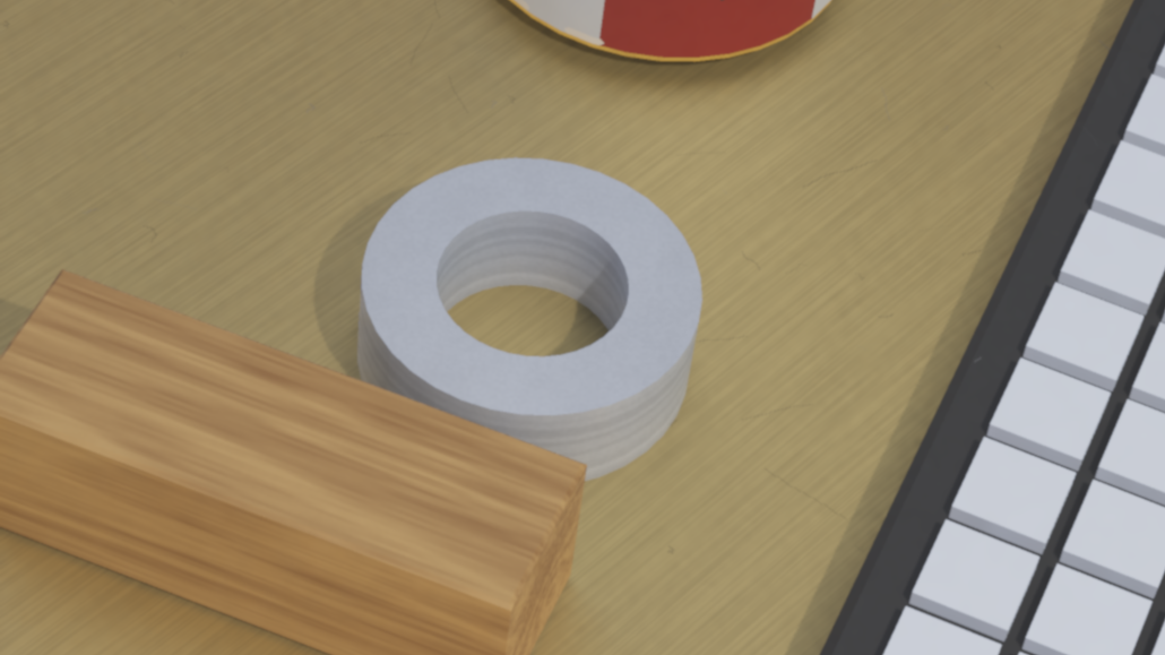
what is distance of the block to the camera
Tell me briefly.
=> Estimated at 0.49 m.
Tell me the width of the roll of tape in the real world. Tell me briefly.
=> The roll of tape: about 0.06 m.
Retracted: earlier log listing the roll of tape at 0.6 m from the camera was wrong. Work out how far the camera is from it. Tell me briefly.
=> Around 0.56 m.
